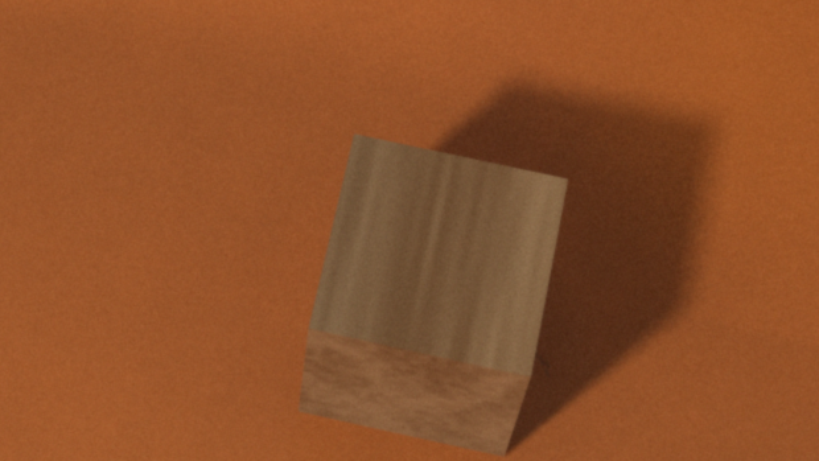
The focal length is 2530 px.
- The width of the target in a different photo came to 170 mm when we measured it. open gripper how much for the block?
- 26 mm
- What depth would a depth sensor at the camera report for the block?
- 291 mm
